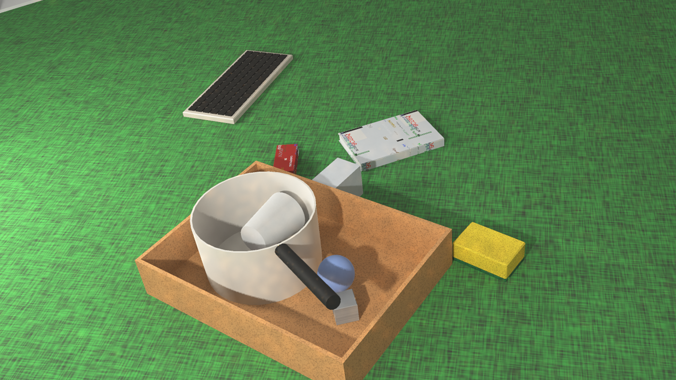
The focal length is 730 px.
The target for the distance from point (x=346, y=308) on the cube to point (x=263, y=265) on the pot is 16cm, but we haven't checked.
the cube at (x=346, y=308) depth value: 107.1cm
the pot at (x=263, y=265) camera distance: 108.7cm
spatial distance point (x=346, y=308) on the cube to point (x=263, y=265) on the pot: 13.9cm
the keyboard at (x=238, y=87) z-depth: 167cm
